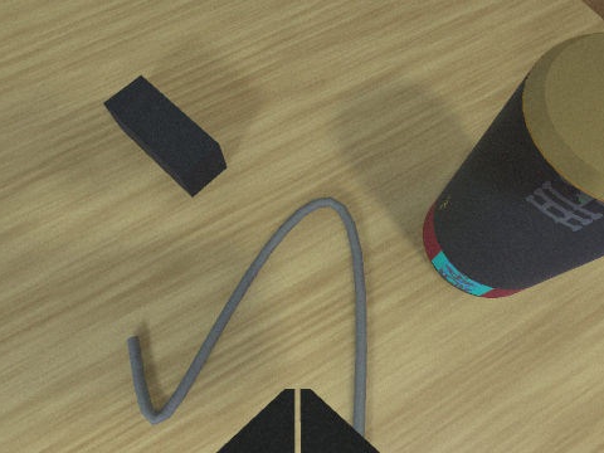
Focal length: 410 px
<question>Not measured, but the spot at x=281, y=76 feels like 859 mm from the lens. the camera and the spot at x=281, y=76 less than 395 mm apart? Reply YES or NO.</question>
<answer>YES</answer>
